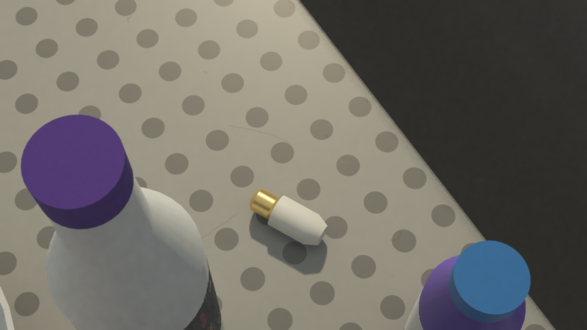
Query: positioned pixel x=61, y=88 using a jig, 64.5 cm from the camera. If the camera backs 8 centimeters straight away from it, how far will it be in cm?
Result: 72.5 centimeters
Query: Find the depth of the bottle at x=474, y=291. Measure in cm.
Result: ~43.1 centimeters
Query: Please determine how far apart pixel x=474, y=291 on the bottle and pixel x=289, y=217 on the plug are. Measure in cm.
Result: ~17.9 centimeters
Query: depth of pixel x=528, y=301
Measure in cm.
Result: ~58.5 centimeters
